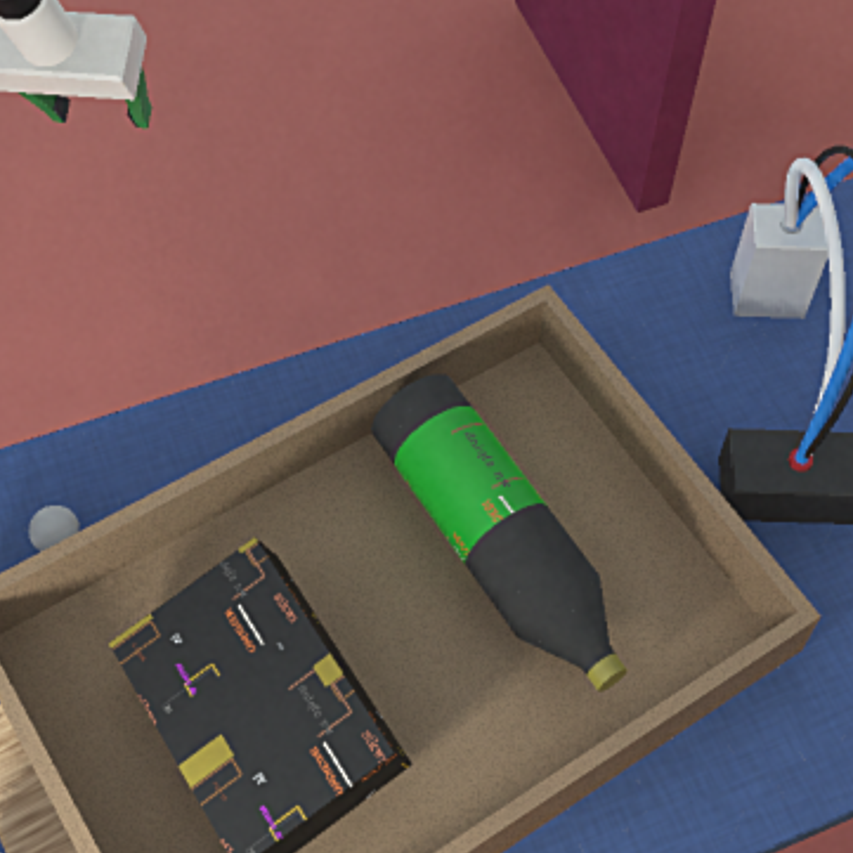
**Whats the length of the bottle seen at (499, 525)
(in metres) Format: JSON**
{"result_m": 0.32}

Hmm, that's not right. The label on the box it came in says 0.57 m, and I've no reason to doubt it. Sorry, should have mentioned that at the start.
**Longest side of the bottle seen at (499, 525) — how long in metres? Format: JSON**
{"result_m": 0.57}

